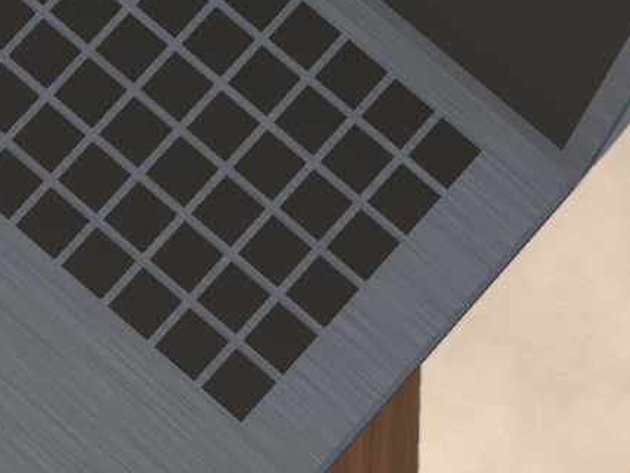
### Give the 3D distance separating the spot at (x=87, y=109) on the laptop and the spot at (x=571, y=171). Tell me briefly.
Straight line: 0.15 m.

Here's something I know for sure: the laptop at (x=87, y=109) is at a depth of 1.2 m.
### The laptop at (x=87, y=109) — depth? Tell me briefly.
Depth: 1.2 m.

